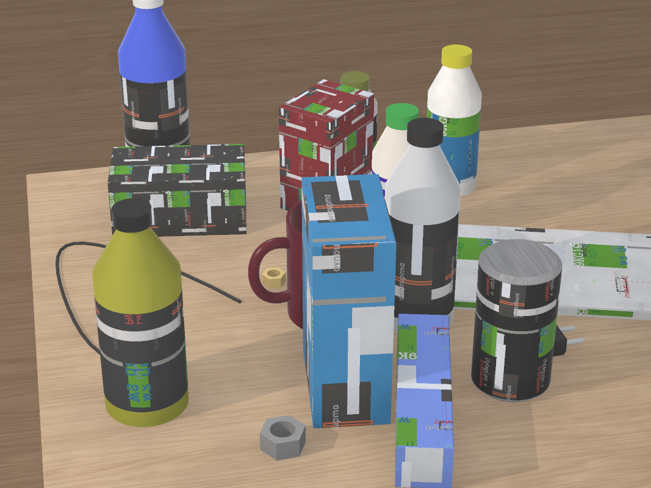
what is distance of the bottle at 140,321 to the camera Estimated at 42.6 inches.
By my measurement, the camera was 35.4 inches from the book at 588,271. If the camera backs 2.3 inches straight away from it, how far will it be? That would be 37.7 inches.
